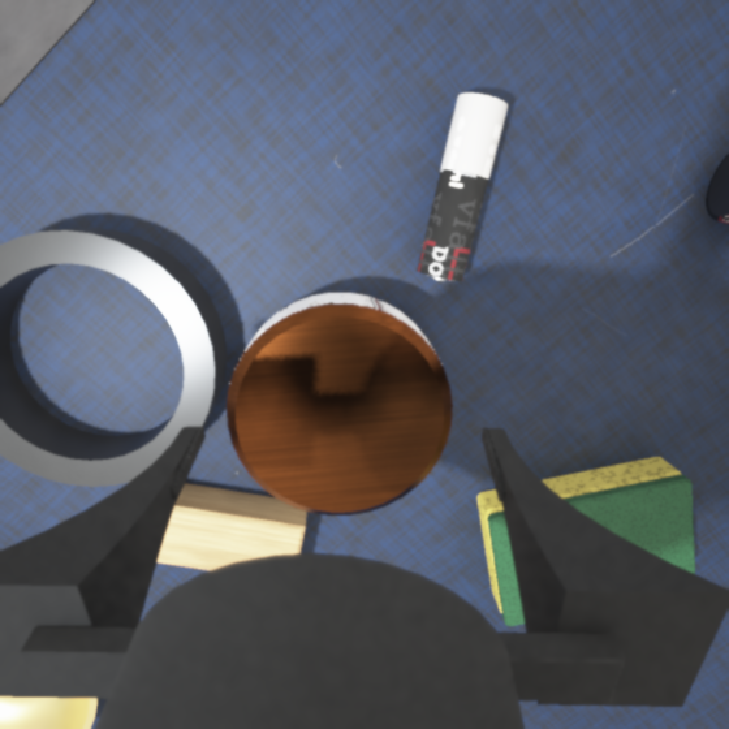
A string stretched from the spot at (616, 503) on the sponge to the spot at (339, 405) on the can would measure 13 cm.
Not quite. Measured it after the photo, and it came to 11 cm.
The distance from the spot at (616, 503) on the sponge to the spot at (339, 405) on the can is 11 cm.
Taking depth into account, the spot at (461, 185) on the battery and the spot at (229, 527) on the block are 14 cm apart.
